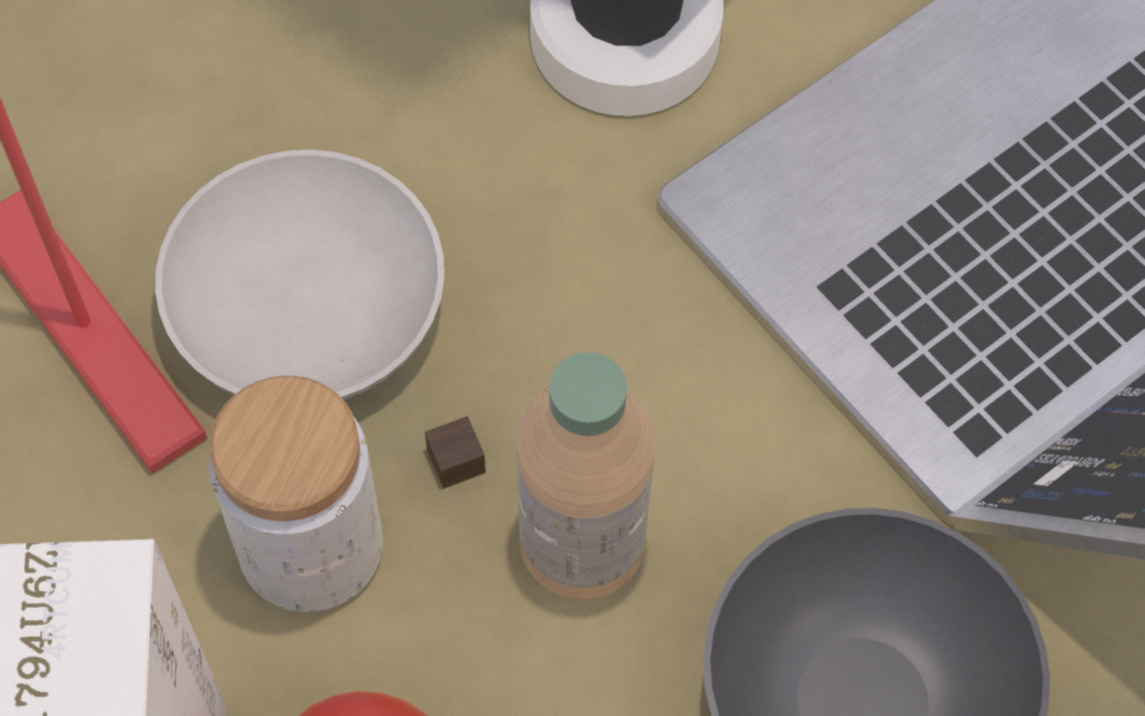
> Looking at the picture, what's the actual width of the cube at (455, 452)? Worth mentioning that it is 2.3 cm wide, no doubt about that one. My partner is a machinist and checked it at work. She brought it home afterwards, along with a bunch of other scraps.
2.3 cm
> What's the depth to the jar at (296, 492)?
~90.2 cm
